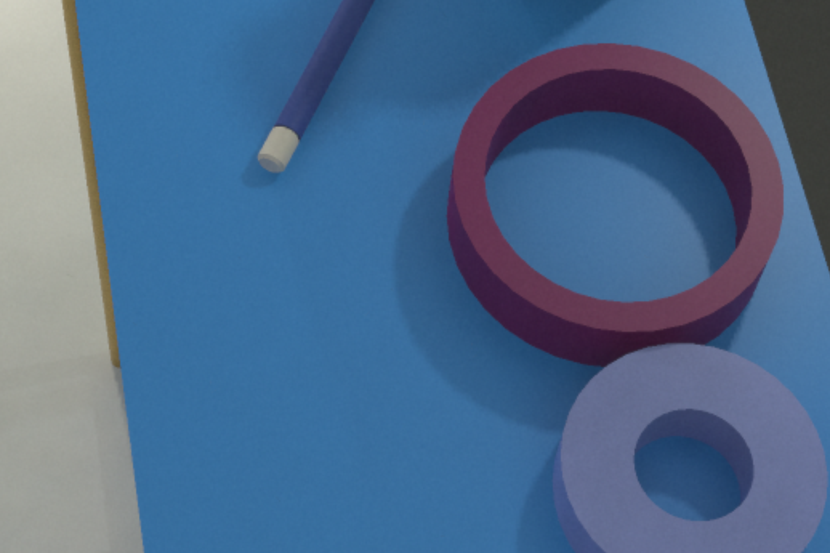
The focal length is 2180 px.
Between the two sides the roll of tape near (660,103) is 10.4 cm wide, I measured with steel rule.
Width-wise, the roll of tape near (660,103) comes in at 10.4 cm.
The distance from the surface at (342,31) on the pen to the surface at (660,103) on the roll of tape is 11 cm.
